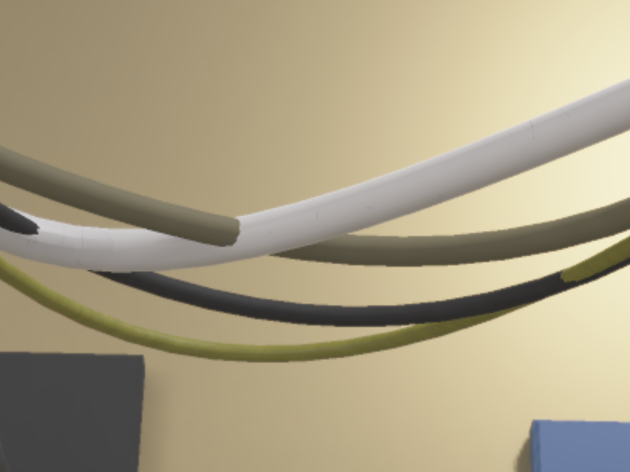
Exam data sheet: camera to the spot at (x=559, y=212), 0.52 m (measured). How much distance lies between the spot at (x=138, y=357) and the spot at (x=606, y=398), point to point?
I get 0.124 m.
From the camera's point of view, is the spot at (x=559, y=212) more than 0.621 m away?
no
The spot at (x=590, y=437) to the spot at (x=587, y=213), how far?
It comes to 0.159 m.
